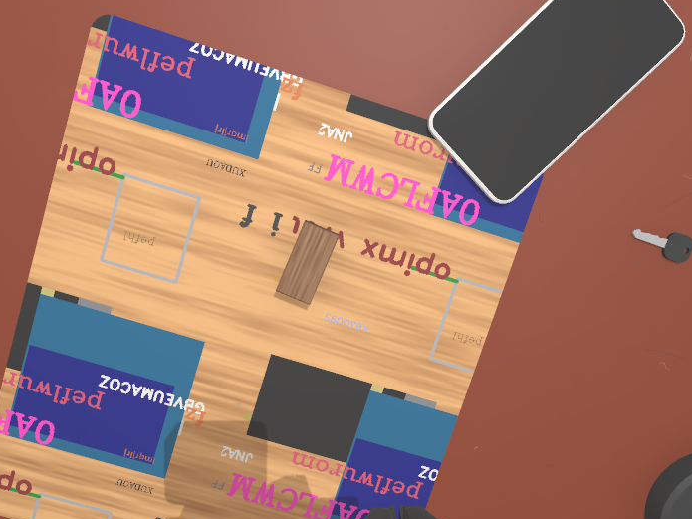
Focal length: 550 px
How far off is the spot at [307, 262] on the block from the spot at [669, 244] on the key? approx 0.242 m
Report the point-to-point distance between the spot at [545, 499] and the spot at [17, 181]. It's about 0.418 m.
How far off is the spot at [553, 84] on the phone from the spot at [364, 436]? Close to 0.263 m.
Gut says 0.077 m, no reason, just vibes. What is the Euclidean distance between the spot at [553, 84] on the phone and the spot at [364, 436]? I get 0.263 m.
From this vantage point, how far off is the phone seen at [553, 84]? Approximately 0.343 m.
